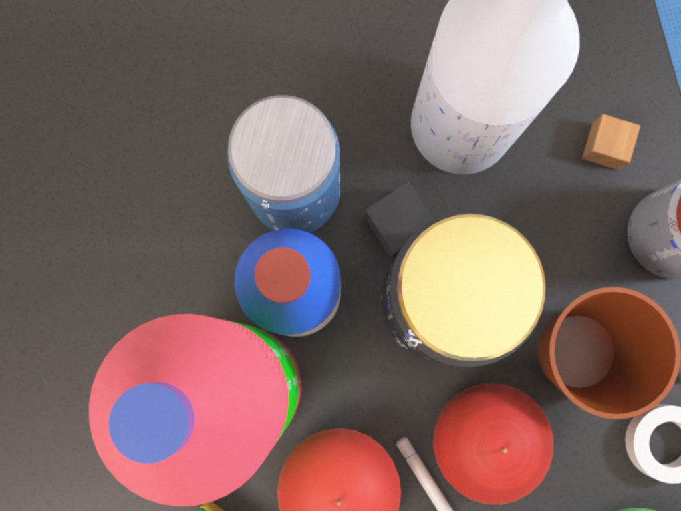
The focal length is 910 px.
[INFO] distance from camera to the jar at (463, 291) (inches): 20
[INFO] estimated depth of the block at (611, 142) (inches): 25
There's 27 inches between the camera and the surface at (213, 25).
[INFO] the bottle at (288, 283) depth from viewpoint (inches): 20
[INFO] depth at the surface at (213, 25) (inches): 27
